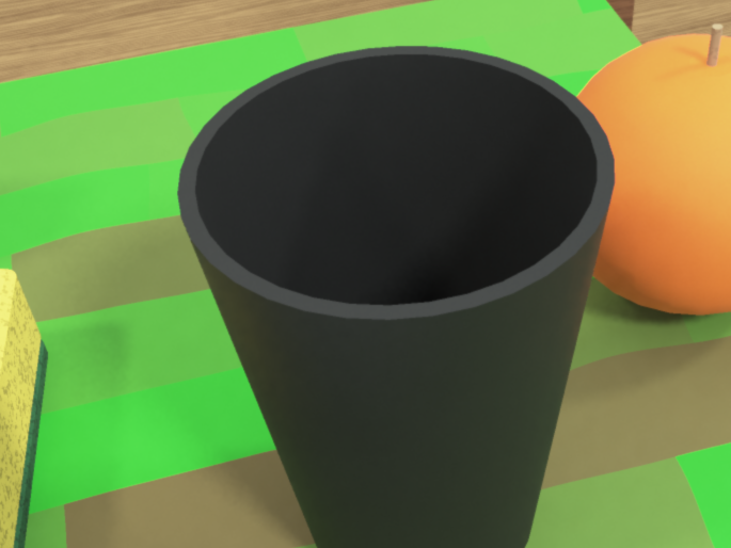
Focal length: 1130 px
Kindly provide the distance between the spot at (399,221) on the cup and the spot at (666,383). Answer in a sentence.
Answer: Measured point to point, the spot at (399,221) on the cup and the spot at (666,383) are 91 millimetres apart.
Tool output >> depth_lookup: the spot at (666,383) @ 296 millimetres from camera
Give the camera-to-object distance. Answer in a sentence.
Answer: Along the camera's viewing axis, the spot at (666,383) is 296 millimetres out.
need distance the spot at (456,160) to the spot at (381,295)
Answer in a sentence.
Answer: In the real scene, the spot at (456,160) and the spot at (381,295) are separated by 40 millimetres, point to point.
